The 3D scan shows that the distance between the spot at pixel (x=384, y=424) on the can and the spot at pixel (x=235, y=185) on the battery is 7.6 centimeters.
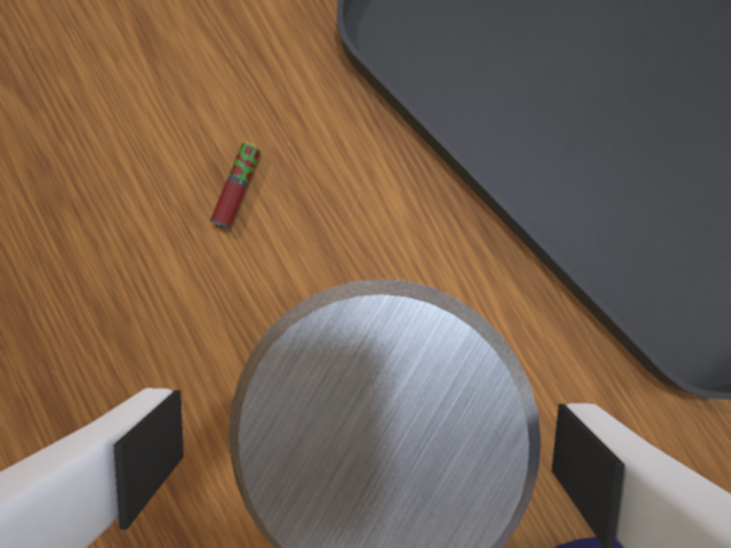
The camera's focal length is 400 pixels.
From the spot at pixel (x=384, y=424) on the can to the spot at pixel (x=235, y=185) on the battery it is 7.6 centimeters.
